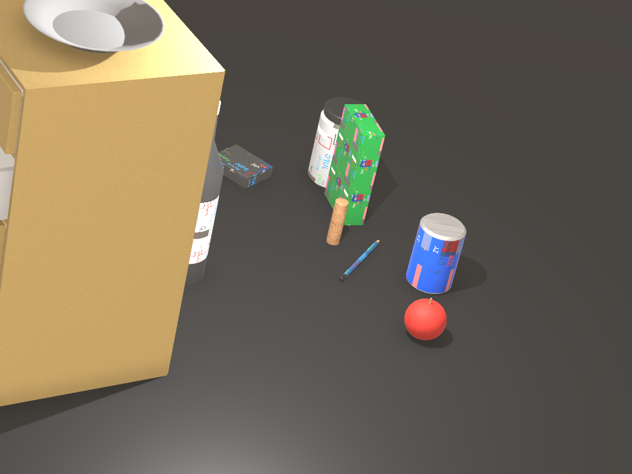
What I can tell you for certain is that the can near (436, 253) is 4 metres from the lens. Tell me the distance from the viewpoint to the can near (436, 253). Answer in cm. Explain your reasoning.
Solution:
Distance from the camera ≈ 400.0 cm, as given
There's nothing to calculate: the depth is 400.0 cm.
